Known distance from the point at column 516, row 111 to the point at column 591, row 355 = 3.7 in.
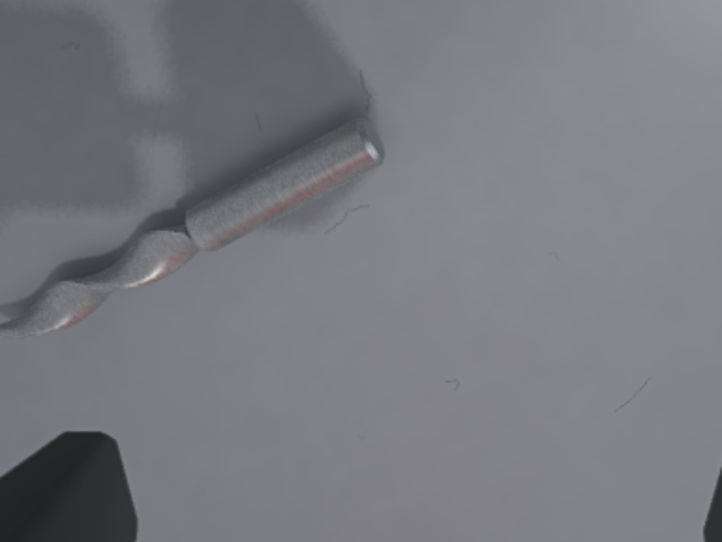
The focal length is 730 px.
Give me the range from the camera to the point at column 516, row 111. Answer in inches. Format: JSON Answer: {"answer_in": 8.2}
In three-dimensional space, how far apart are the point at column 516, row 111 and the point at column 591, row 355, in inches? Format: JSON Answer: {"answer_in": 3.7}
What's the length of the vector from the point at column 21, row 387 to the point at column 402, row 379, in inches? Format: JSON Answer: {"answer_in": 5.5}
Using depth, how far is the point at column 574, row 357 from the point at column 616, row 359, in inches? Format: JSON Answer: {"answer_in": 0.6}
